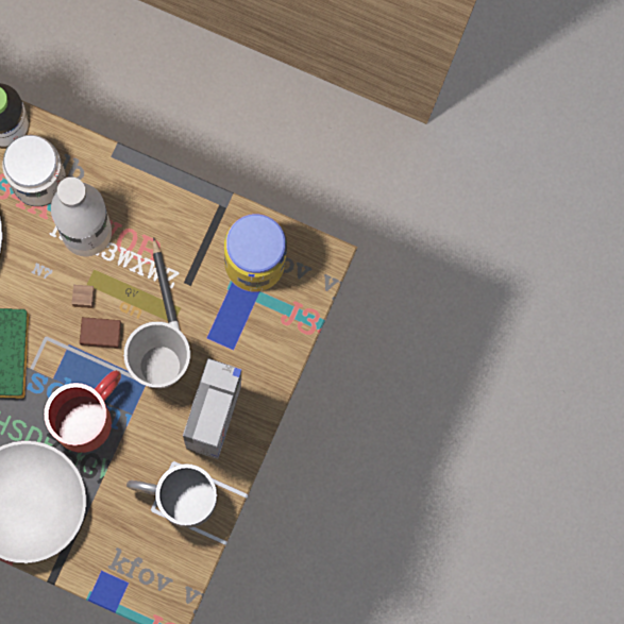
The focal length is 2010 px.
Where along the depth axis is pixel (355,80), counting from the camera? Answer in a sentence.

The depth of pixel (355,80) is 9.7 feet.

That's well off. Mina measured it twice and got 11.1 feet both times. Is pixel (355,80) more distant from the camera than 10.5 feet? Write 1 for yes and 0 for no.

1

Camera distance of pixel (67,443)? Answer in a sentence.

The z-distance from the camera to pixel (67,443) is 8.3 feet.

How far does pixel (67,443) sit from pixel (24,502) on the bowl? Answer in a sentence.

The Euclidean distance from pixel (24,502) on the bowl to pixel (67,443) measures 0.5 feet.

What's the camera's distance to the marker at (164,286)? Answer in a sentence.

The marker at (164,286) is at a depth of 8.8 feet.

